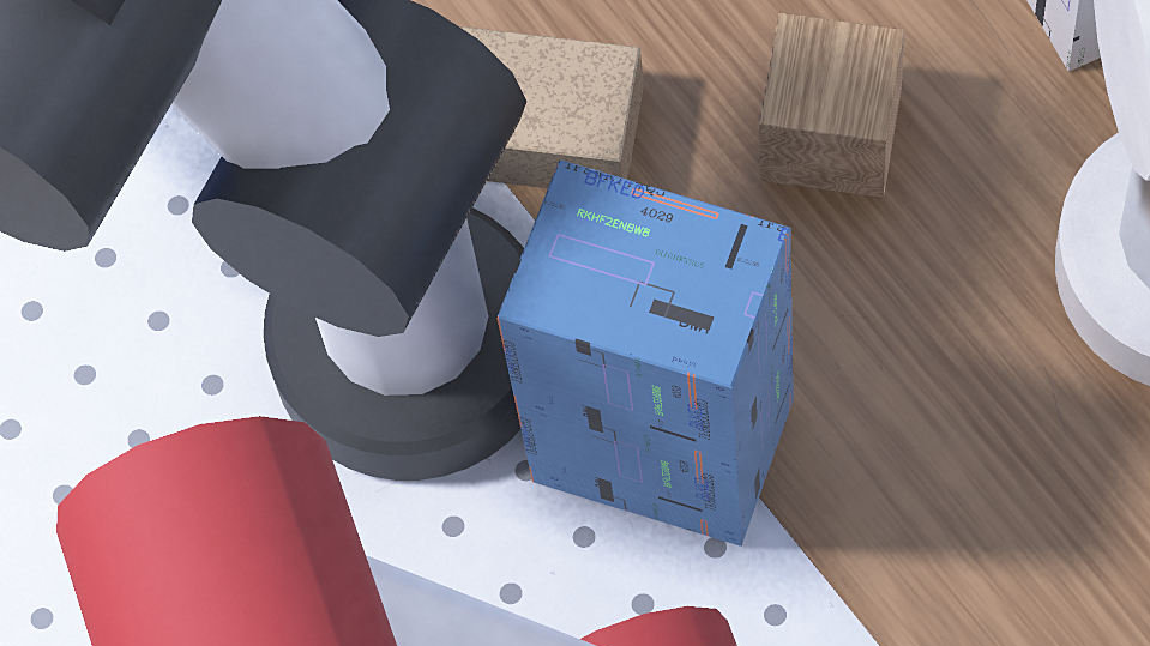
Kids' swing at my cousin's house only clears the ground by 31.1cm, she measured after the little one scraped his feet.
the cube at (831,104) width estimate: 5.3cm
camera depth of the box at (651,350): 118.5cm
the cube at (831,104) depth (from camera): 134.4cm
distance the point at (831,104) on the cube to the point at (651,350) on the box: 20cm
